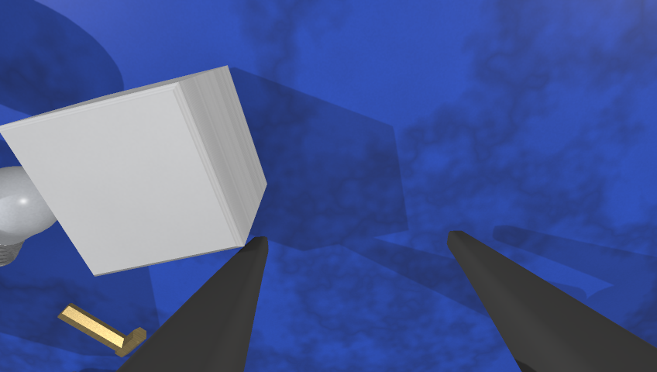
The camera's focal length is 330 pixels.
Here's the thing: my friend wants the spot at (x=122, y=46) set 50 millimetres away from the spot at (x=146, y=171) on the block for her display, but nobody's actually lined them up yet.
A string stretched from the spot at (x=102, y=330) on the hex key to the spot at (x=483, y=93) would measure 201 millimetres.
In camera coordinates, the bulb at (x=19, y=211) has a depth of 114 millimetres.
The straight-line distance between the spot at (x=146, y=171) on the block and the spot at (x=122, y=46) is 59 millimetres.
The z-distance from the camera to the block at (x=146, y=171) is 84 millimetres.
